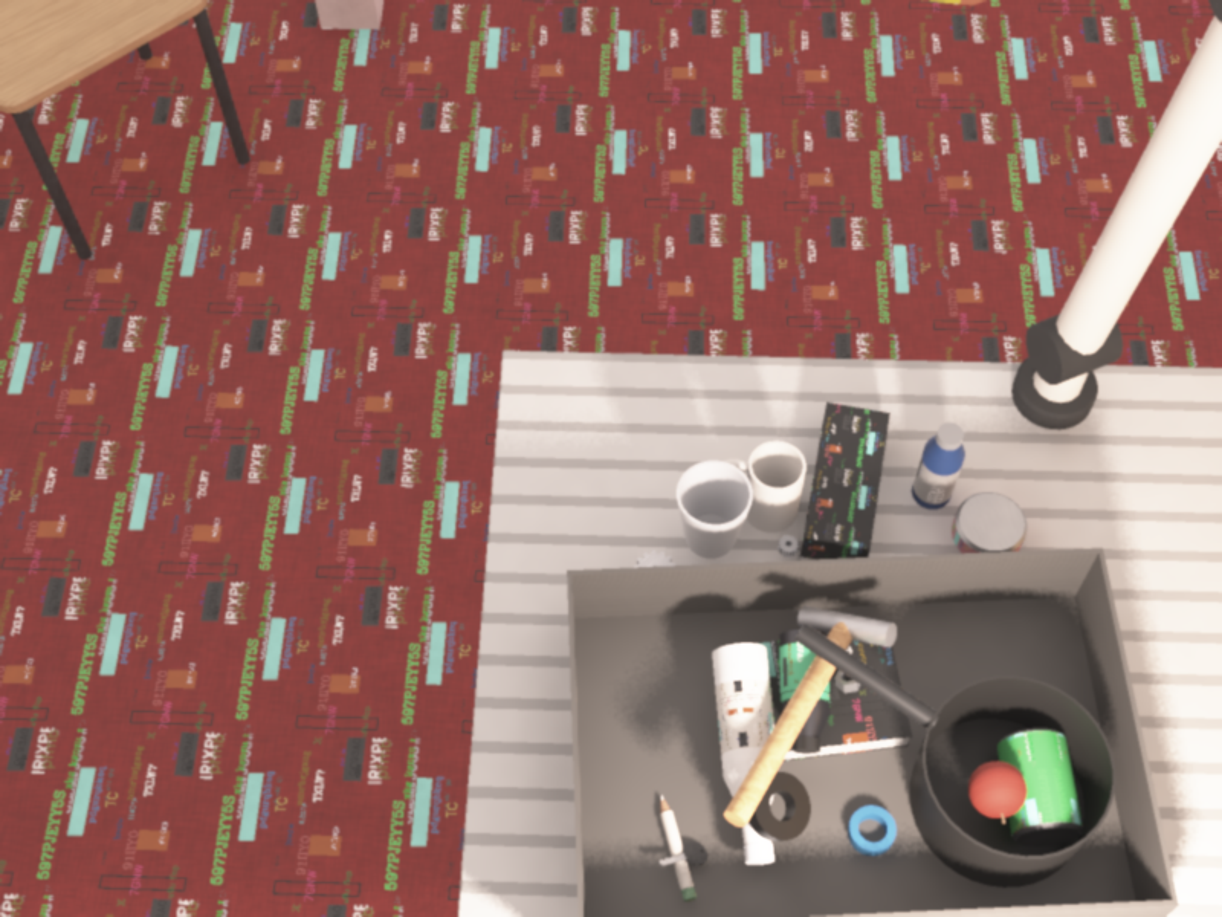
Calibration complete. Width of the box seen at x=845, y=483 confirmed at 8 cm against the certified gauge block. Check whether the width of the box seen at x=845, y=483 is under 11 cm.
yes
